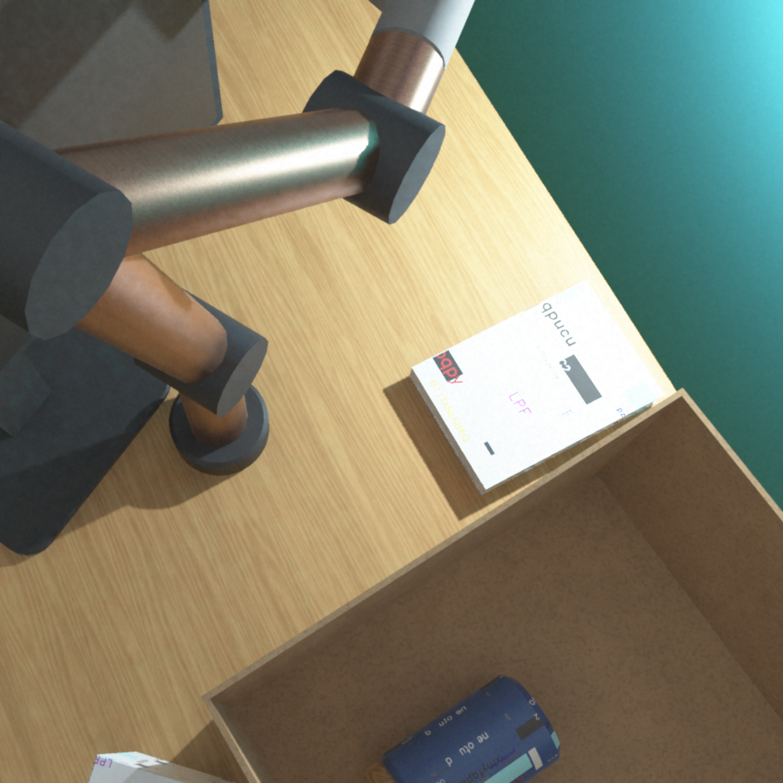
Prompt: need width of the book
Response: 13.4 cm

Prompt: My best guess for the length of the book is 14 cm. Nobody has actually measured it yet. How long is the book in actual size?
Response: 19.7 cm

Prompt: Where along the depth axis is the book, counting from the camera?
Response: 91.6 cm

